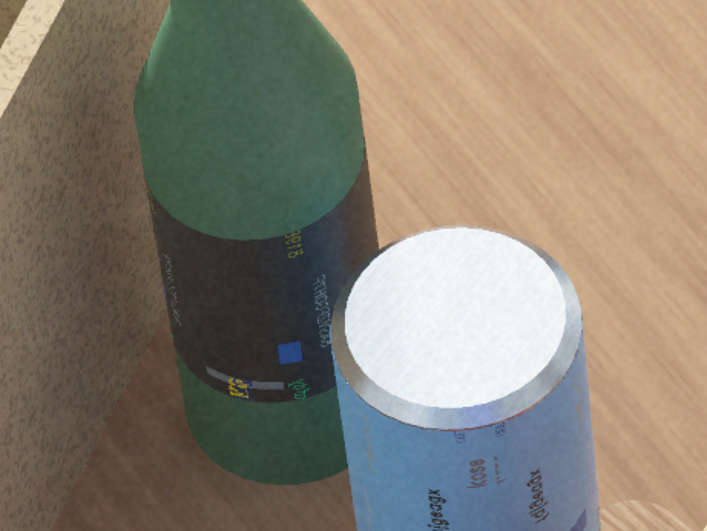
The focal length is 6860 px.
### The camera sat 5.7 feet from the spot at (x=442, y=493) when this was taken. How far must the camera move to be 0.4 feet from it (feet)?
5.3 feet

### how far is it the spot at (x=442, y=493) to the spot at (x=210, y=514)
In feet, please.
0.4 feet

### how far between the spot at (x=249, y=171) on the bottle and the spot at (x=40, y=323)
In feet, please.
0.3 feet

